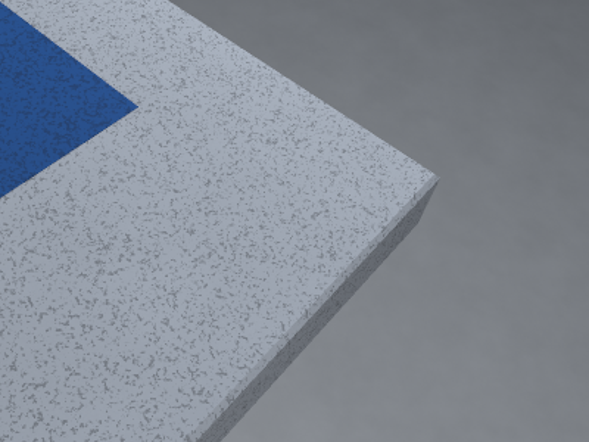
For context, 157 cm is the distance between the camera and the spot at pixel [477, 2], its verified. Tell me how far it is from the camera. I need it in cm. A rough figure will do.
157
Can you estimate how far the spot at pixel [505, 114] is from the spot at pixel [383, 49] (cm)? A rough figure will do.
22
